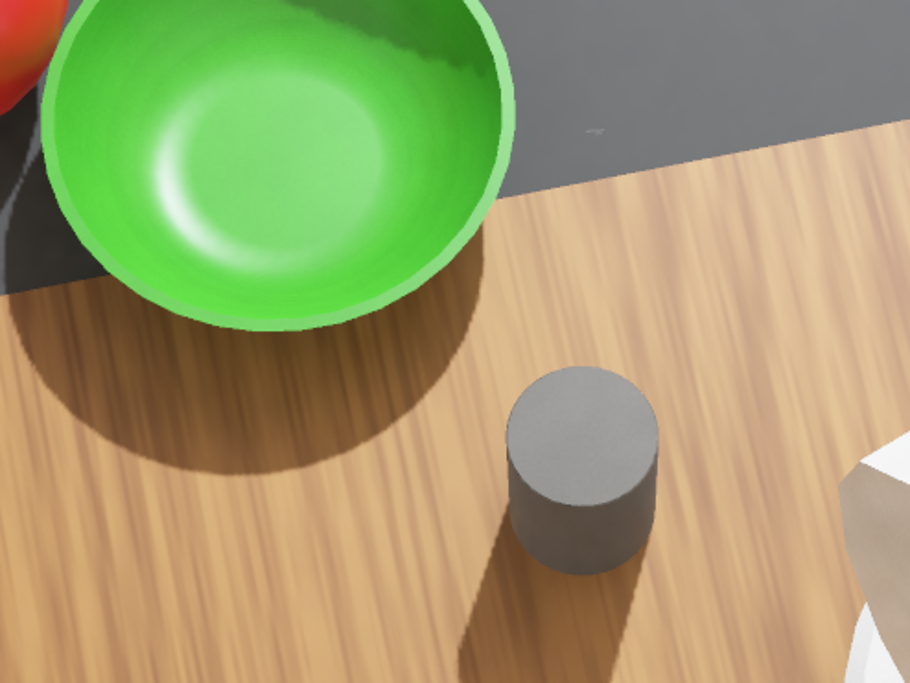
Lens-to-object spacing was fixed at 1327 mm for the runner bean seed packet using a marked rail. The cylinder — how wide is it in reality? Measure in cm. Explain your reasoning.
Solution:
Distance ≈ 84.1 cm
Endpoints: (509, 471), (656, 471)
Apparent span = 656 - 509 = 147 px
Focal length ≈ 3830 px
True span = distance * apparent span / focal length = 84.1 * 147 / 3830 = 3.2 cm
